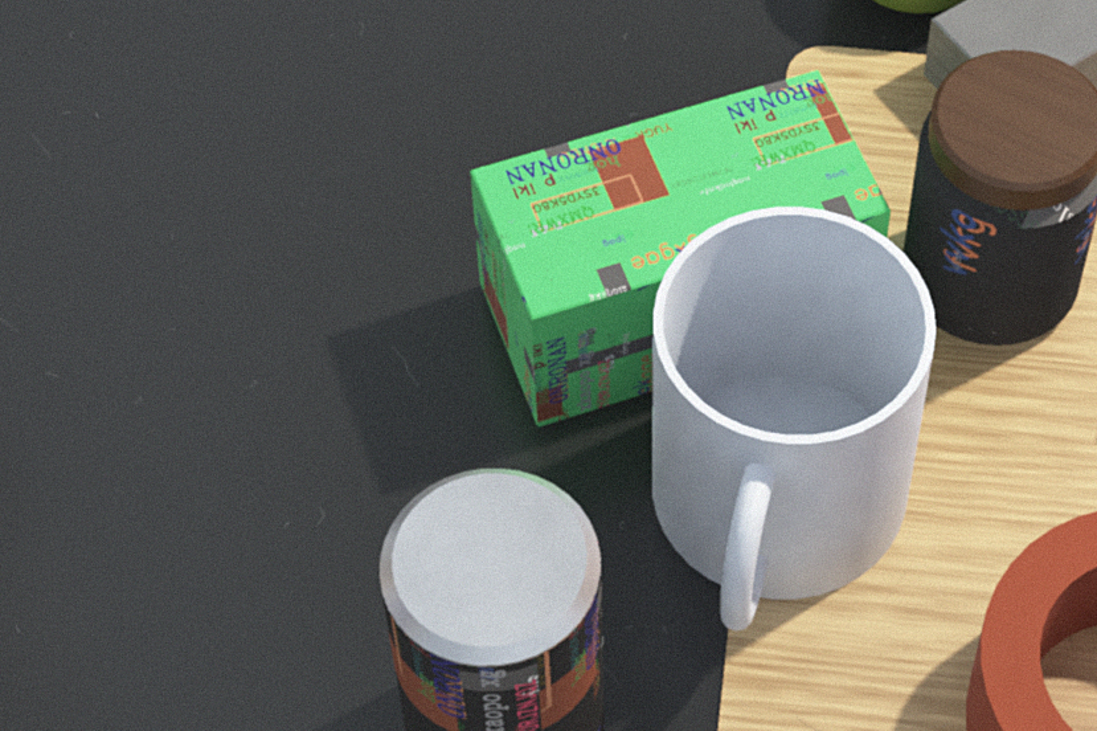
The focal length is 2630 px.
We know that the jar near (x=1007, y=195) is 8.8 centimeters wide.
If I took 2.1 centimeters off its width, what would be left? That comes to 6.7 centimeters.
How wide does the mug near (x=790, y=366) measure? 12 centimeters wide.
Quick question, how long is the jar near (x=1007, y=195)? It's 15.1 centimeters long.
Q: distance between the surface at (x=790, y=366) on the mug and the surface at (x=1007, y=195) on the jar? 15 centimeters
